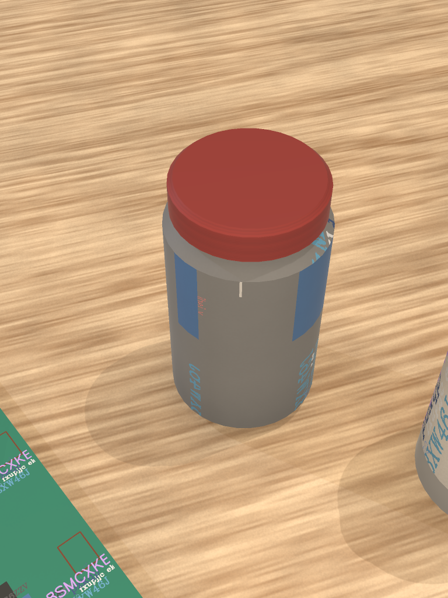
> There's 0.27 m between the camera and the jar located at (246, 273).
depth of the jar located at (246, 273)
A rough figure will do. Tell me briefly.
Depth: 0.27 m.
